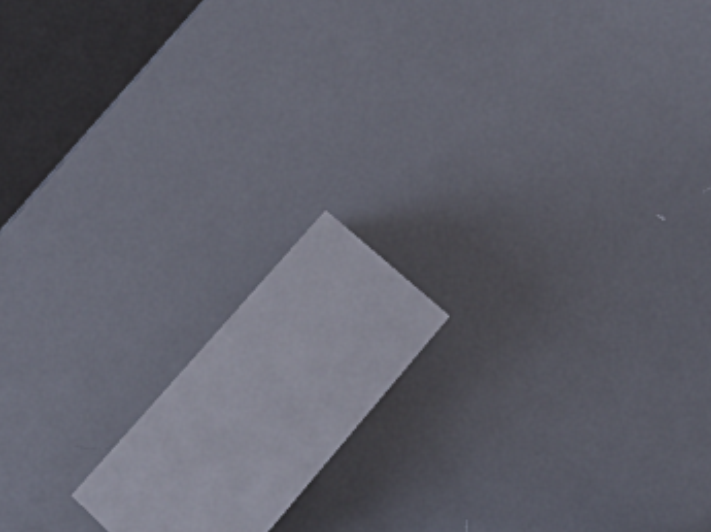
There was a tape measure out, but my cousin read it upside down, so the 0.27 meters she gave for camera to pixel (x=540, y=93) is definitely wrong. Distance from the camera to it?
~0.251 meters
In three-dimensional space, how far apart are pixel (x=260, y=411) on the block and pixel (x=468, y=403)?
~0.057 meters
